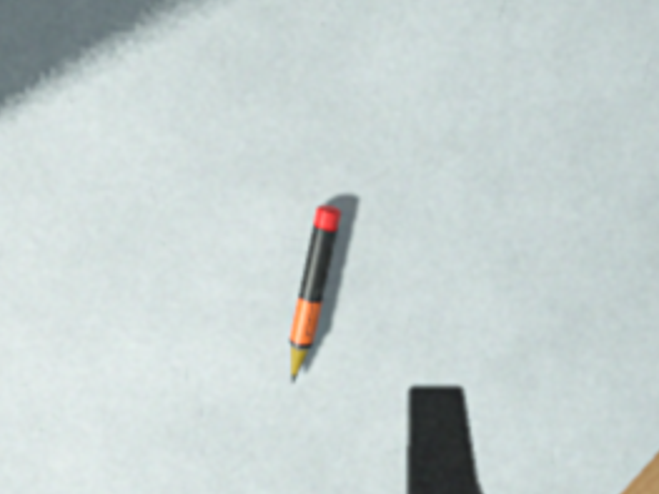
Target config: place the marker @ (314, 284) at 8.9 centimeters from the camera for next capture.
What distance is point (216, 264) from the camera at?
About 31.7 centimeters.
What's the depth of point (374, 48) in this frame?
About 28.4 centimeters.
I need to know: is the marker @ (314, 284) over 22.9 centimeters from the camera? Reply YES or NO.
YES.
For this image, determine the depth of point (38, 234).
About 31.8 centimeters.
